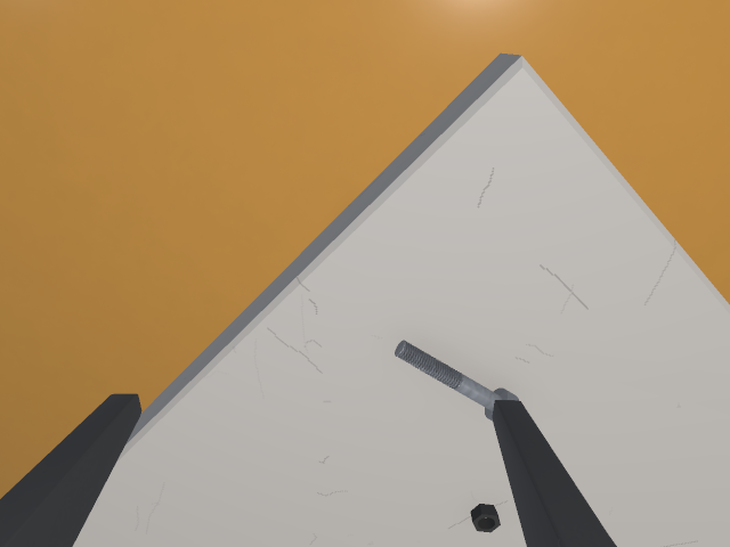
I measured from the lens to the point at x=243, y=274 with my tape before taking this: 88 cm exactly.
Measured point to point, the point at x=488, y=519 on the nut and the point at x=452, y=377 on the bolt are 6 cm apart.
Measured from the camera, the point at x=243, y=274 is 88 cm away.
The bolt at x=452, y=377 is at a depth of 12 cm.
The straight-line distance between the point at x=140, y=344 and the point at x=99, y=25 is 55 cm.
